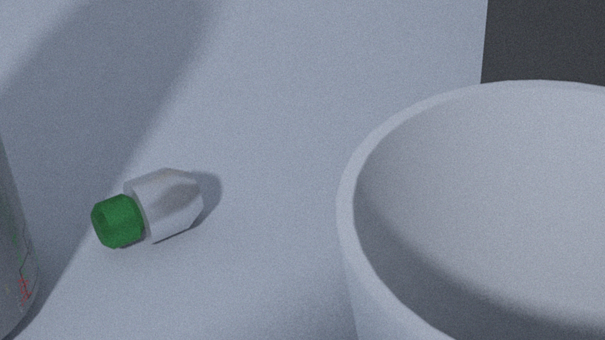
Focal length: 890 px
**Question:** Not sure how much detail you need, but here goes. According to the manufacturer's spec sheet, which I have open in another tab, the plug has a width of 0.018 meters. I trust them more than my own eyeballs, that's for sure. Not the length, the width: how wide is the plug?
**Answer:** 0.018 meters.

